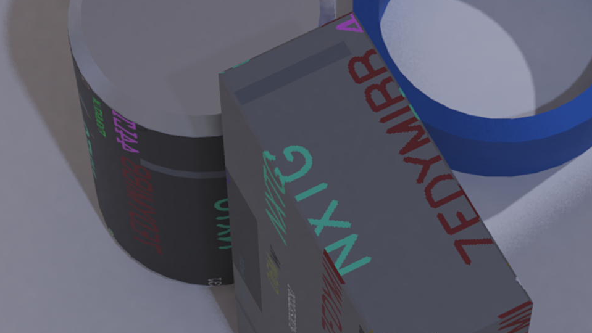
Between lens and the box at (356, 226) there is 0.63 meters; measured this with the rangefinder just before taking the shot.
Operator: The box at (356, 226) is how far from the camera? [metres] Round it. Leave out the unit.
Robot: 0.63
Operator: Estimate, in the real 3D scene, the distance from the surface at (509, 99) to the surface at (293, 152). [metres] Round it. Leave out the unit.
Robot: 0.21
